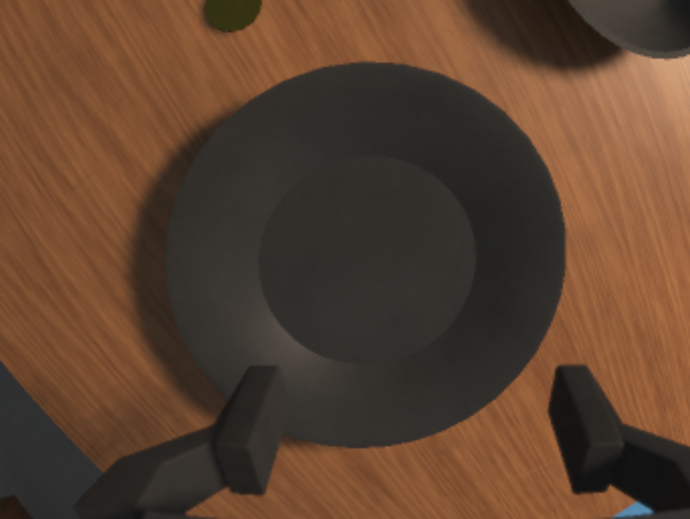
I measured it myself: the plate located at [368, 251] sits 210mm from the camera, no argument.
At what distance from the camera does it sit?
210mm
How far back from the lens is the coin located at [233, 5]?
About 181mm
